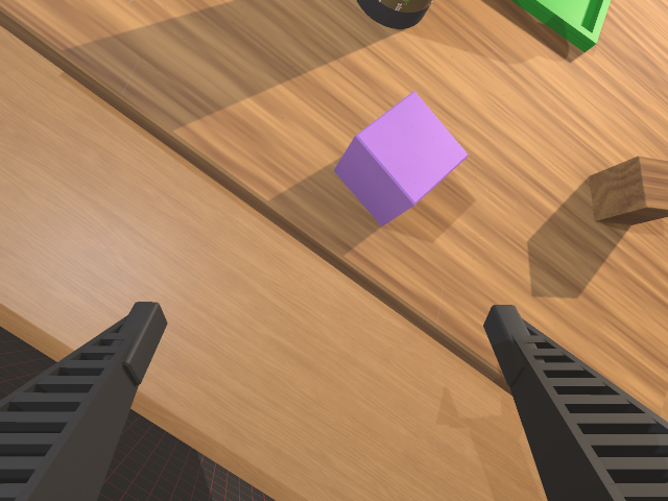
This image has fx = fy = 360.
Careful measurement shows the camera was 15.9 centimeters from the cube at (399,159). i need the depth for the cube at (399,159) According to the information above, 15.9 centimeters.
